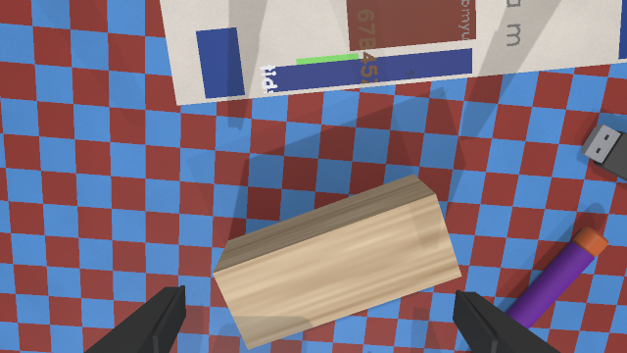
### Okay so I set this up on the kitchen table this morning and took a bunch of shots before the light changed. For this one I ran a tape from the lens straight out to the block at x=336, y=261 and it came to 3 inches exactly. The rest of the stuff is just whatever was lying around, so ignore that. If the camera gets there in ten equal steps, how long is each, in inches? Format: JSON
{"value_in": 0.3}

